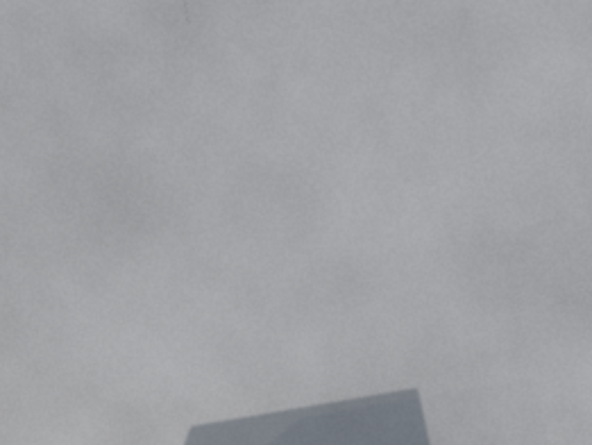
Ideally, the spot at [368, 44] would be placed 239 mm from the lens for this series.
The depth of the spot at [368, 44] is 251 mm.
